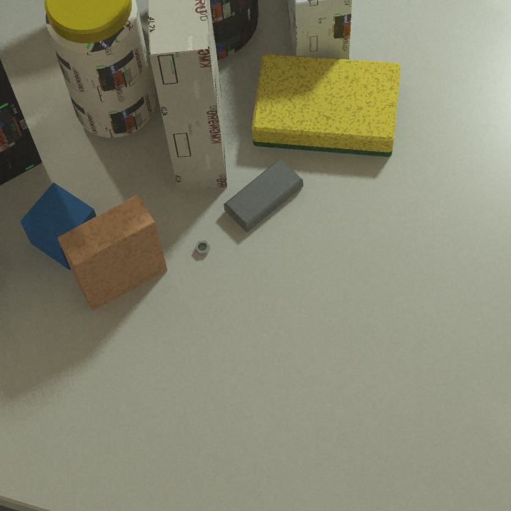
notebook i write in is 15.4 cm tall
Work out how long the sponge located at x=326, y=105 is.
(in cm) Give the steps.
Depth ≈ 92.0 cm
Edge pixels: (255, 98), (396, 110)
Span in pixels = √((396 - 255)² + (110 - 98)²) = 142 px
Focal length ≈ 1240 px
True span = depth · span in pixels / focal length = 92.0 · 142 / 1240 = 10.5 cm
